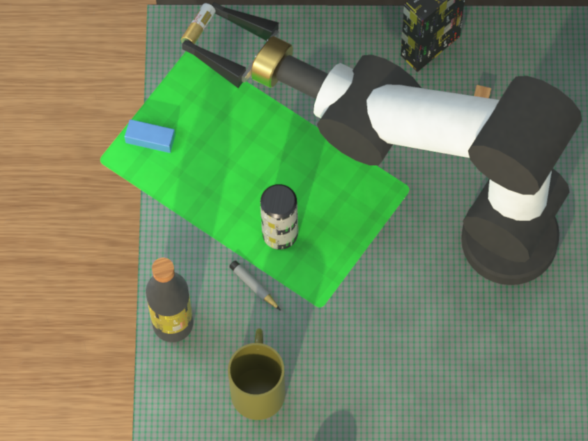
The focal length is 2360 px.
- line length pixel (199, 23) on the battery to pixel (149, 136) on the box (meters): 0.2
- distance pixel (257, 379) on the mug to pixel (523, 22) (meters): 0.7
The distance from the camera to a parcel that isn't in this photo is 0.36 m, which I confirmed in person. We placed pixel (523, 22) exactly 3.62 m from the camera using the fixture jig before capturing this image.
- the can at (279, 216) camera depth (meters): 3.37
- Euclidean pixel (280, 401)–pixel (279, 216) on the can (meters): 0.26
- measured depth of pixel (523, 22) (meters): 3.62
